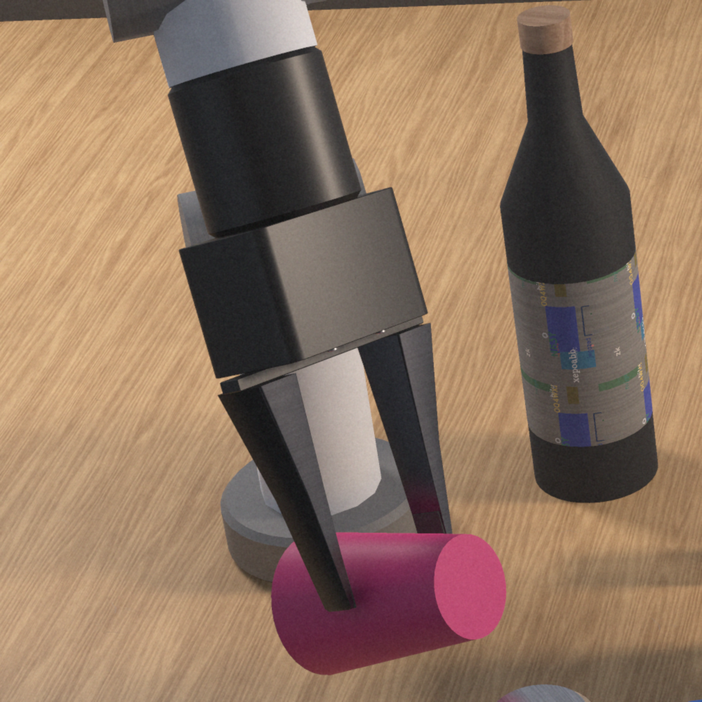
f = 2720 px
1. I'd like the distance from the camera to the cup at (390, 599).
Estimated at 1.25 m.
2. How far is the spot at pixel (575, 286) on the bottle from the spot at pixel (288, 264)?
Roughly 0.37 m.
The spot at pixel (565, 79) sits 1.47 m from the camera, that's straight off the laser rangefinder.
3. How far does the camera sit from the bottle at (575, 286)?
Depth: 1.5 m.
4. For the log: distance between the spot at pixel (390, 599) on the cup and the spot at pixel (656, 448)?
0.42 m
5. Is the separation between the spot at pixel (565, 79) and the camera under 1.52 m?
yes
